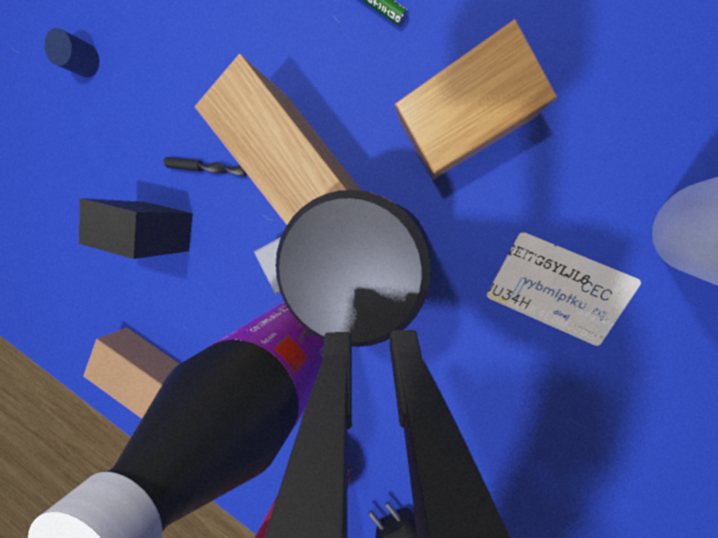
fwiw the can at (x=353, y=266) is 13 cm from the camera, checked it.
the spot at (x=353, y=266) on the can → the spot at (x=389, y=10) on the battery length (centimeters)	18
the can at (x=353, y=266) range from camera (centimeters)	13
